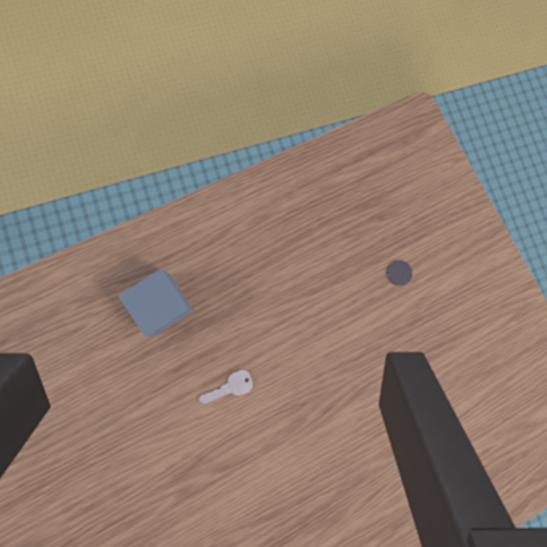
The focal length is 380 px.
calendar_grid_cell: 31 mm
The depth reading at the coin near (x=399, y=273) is 351 mm.
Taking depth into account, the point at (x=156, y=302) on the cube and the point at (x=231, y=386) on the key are 97 mm apart.
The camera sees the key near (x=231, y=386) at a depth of 325 mm.
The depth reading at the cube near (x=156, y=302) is 294 mm.
